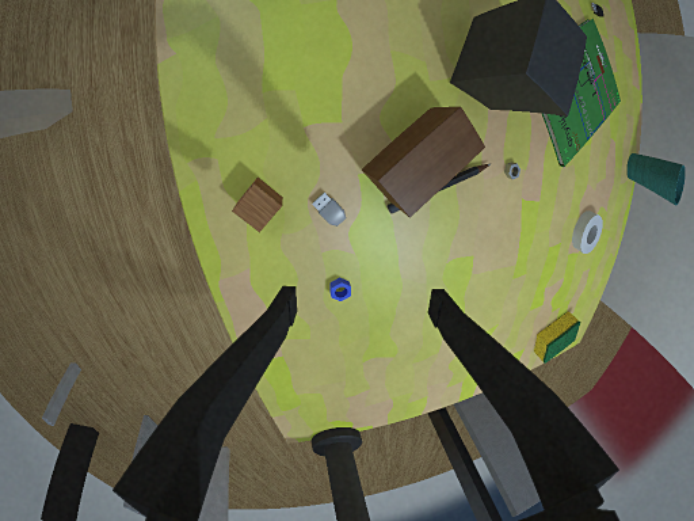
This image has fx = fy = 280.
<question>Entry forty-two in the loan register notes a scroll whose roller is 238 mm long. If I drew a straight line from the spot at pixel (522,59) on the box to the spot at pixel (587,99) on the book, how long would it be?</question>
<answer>about 227 mm</answer>
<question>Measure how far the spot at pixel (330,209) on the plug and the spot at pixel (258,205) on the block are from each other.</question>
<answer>about 61 mm</answer>
